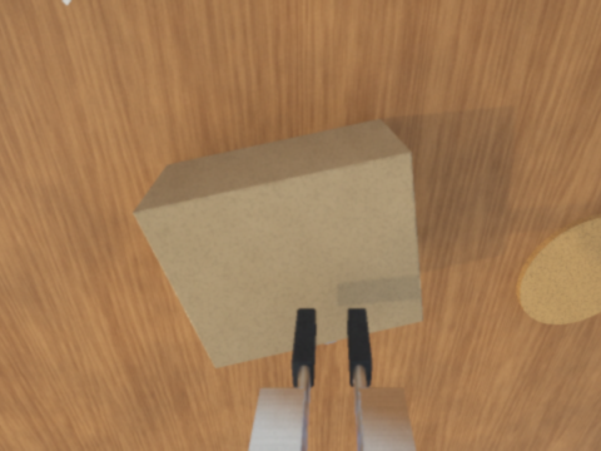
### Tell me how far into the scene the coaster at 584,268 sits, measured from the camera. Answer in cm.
22.1cm

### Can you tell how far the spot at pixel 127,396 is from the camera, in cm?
25.9cm

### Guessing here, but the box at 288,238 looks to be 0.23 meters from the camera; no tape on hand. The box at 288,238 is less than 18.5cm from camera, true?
yep

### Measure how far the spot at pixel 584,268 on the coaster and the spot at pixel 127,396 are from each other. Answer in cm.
31.1cm

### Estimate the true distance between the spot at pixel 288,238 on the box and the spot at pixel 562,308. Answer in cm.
21.3cm

